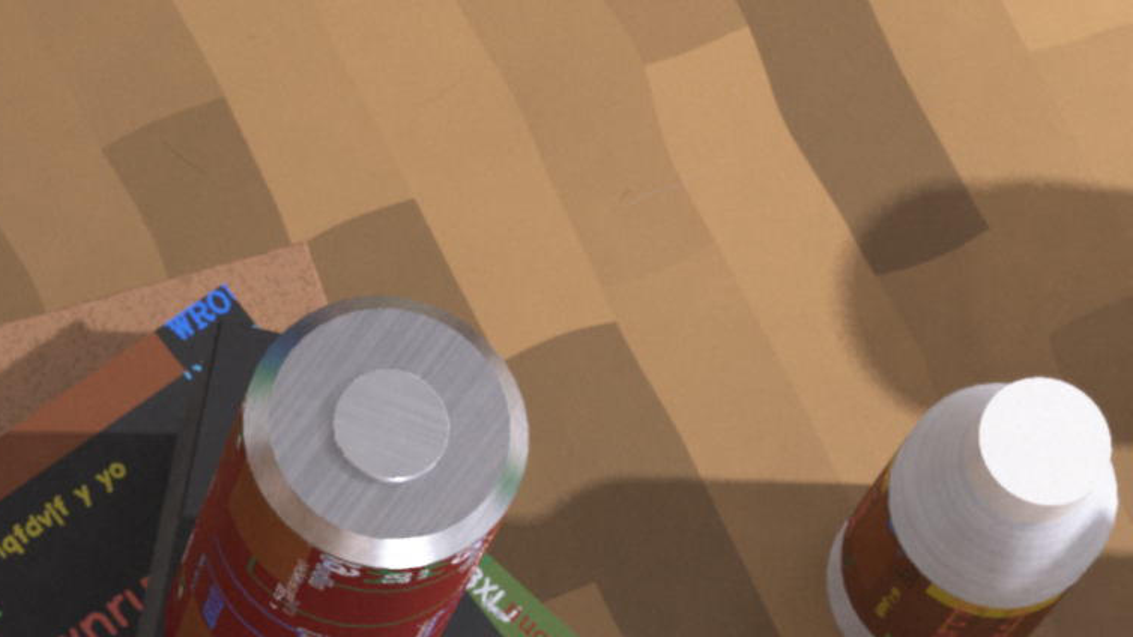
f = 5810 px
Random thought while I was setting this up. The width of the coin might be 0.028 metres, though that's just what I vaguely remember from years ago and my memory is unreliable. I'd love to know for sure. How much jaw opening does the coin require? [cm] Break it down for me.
Distance ≈ 106.1 cm
Edges: (337, 403), (442, 448)
Apparent span = √((442 - 337)² + (448 - 403)²) = 114 px
Real span = distance · apparent span / focal length = 106.1 · 114 / 5810 = 2.1 cm
